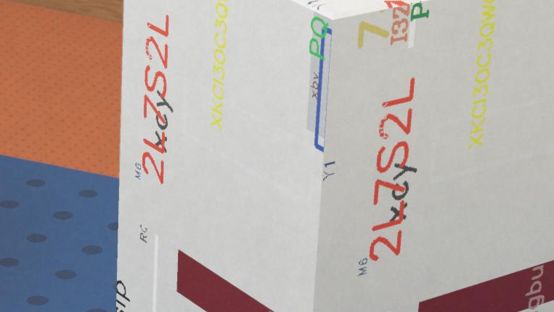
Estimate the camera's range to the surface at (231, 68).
I'd estimate 39 cm.
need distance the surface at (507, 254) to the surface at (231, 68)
~7 cm
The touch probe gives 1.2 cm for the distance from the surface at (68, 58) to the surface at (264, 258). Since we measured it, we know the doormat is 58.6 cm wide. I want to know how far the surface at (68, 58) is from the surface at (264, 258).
About 281.9 cm, going by the photo. Is 1.2 cm a typo?
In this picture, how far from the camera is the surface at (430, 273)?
40.1 cm or so.
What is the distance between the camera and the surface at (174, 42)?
Around 40.4 cm.
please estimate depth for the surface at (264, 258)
It's about 39.3 cm away.
